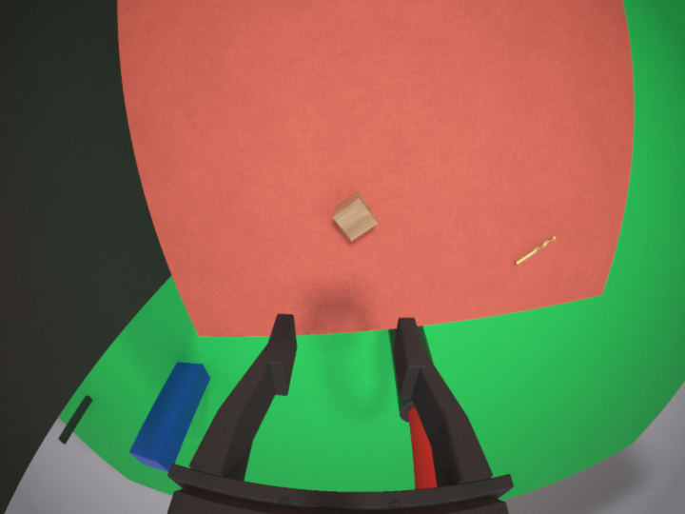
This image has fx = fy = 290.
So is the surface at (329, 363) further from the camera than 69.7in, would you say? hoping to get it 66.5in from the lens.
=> No.
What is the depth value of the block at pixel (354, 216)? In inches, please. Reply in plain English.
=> I'd say 12.3in.
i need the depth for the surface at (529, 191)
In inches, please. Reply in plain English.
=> About 12.7in from the camera.
